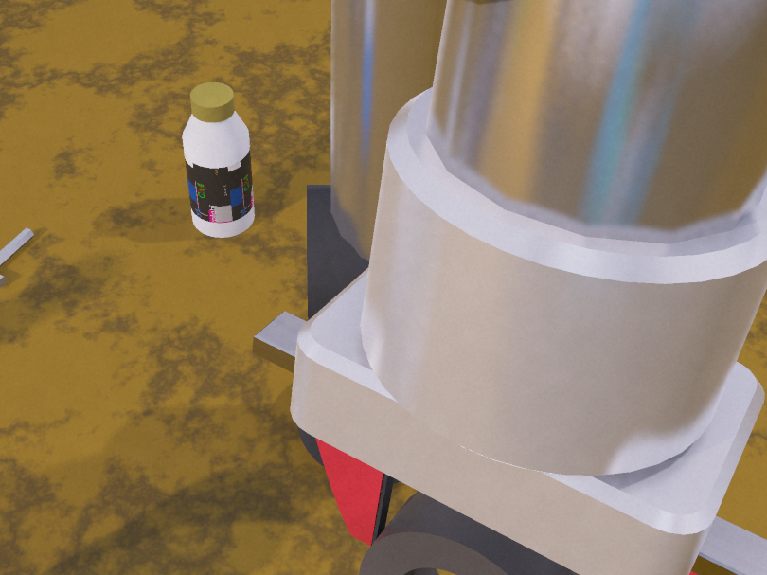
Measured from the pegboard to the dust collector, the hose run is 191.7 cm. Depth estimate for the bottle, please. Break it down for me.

Physical size: about 11.9 cm
Endpoints: (209, 82), (226, 236)
Size in the image = sqrt((226 - 209)^2 + (236 - 82)^2) = 155 px
Focal length: about 1050 px
Depth = focal length * physical size / size in the image = 1050 * 11.9 / 155 = 80.6 cm
